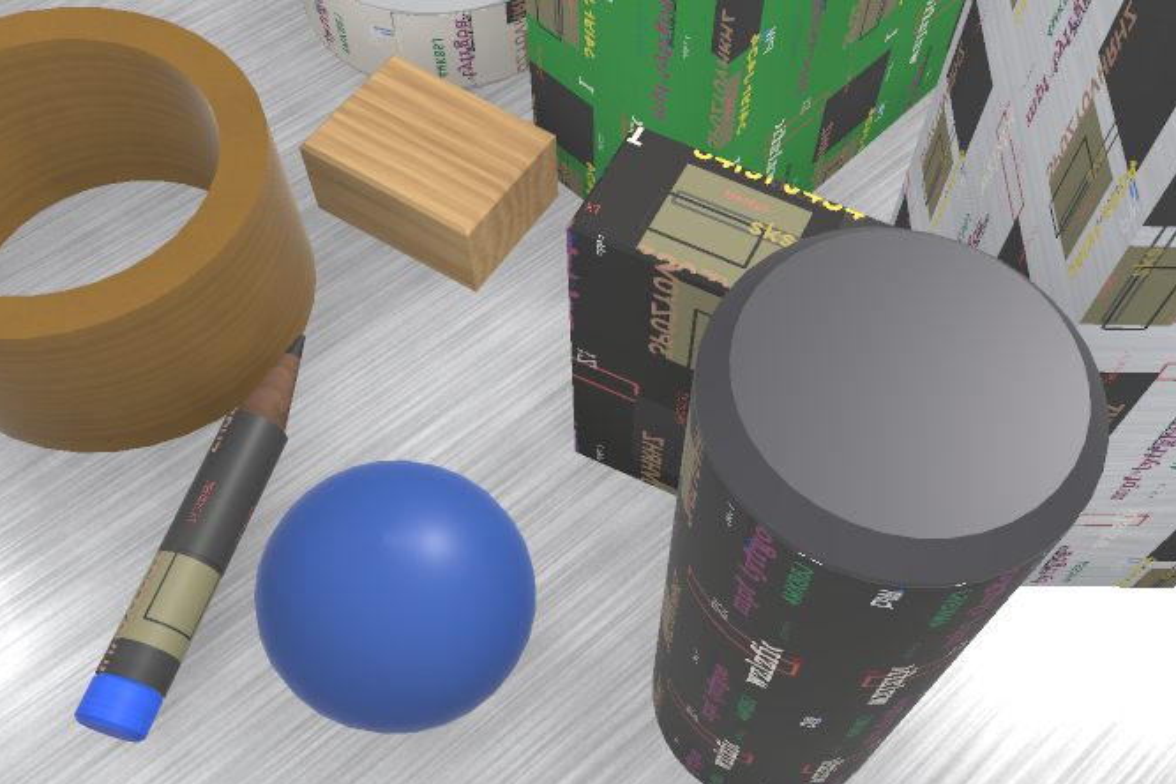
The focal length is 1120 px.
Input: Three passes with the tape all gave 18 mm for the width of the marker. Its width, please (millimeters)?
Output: 18
